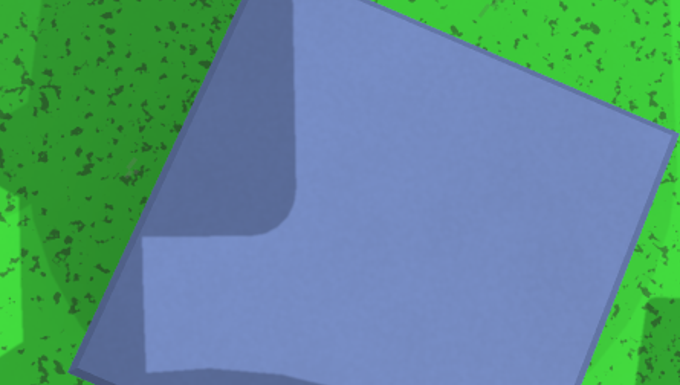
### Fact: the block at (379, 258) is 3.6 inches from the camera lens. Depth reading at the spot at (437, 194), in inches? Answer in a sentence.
The depth of the spot at (437, 194) is 3.6 inches.

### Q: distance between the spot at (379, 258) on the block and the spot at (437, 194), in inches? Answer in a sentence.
Between the spot at (379, 258) on the block and the spot at (437, 194), the distance is 0.3 inches.

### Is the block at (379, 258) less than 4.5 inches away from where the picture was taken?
Yes.

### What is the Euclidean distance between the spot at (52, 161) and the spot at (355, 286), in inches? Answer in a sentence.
As the crow flies, the spot at (52, 161) to the spot at (355, 286) is 2.1 inches.

